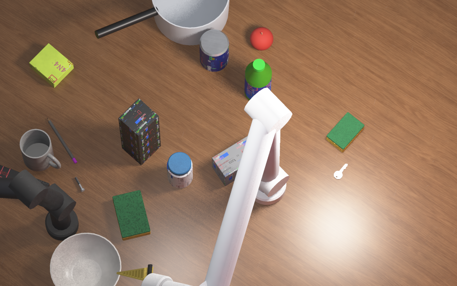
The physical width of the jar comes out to 0.06m.
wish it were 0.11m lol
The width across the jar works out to 0.06m.
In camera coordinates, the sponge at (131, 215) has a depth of 5m.
